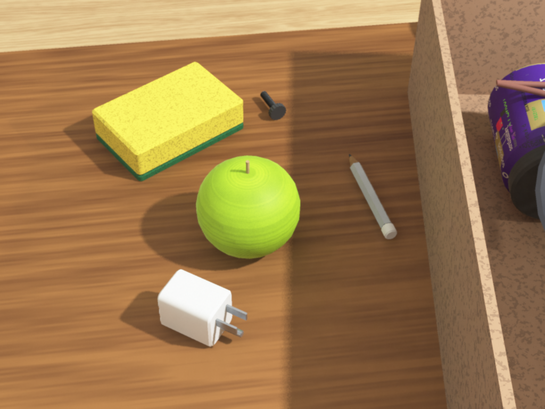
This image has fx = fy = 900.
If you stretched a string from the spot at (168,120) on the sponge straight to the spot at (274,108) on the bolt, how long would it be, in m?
approximately 0.09 m
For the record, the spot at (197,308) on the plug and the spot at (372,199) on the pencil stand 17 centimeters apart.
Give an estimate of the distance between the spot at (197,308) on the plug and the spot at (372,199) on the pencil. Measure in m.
0.17 m
